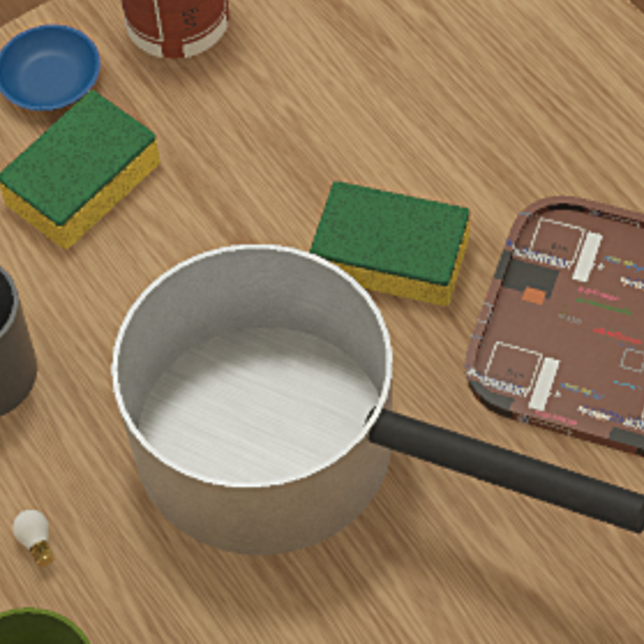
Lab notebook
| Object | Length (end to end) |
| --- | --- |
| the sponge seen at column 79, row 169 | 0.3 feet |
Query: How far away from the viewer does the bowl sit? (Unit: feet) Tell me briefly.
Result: 5 feet.
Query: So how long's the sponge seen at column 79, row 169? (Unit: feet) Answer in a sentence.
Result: The answer is 0.3 feet.
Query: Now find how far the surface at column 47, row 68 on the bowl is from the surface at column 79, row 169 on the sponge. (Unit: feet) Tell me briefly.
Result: Straight line: 0.4 feet.
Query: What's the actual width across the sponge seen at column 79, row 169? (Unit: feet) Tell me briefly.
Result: 0.2 feet wide.
